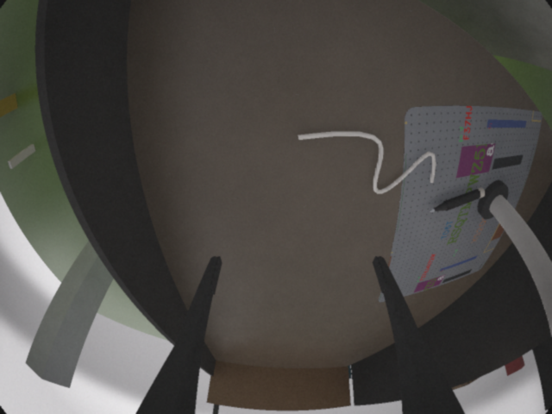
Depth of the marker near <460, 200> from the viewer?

I'd estimate 27.4 cm.

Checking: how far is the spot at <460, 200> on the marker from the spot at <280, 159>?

Around 32.3 cm, point to point.

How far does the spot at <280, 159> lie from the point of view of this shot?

Close to 27.2 cm.

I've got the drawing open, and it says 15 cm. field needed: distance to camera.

Depth: 15 cm.

